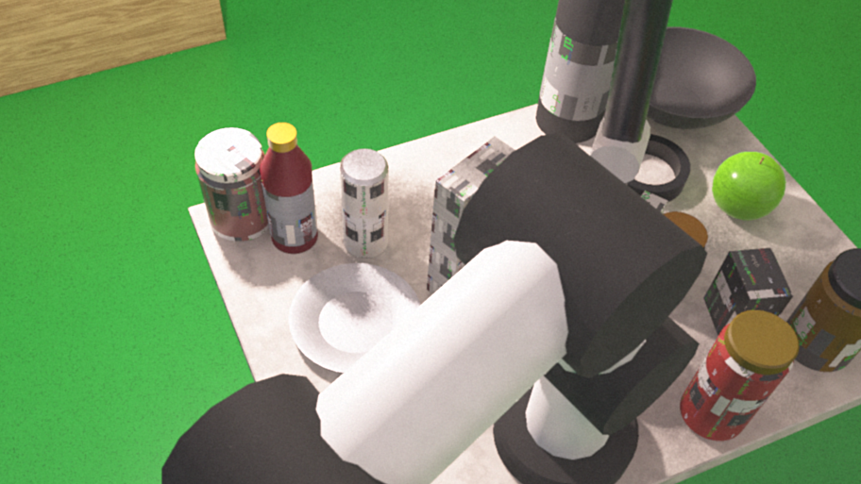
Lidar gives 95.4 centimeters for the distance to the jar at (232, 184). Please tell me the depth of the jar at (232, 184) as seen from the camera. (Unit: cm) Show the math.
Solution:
Depth = 95.4 cm, as given
So the depth is 95.4 cm.
